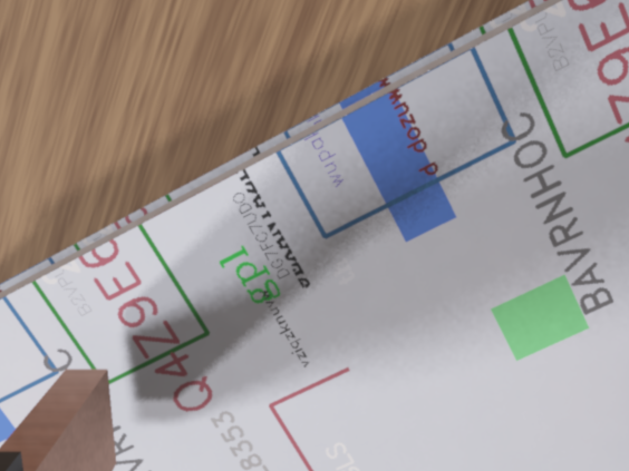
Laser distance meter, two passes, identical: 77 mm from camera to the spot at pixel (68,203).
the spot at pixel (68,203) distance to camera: 77 mm
